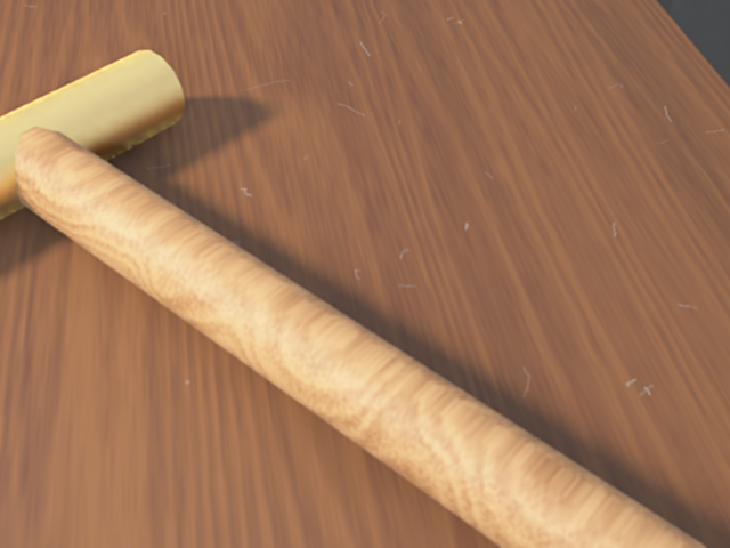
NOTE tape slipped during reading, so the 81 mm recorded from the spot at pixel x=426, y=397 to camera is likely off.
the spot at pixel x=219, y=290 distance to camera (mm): 243
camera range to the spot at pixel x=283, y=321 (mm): 235
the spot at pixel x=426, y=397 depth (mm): 218
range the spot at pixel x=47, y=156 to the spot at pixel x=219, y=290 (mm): 75
